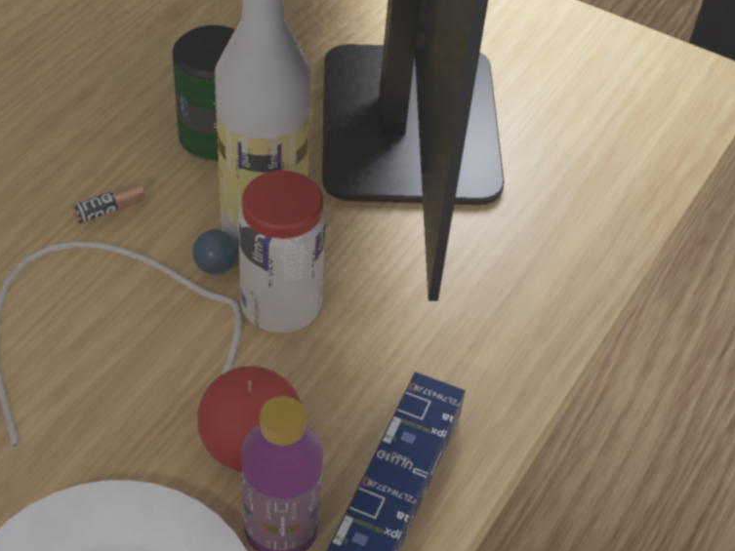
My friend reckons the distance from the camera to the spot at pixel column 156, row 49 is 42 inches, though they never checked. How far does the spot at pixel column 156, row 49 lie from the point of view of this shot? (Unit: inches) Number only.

50

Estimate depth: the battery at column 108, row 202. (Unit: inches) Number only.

43.4

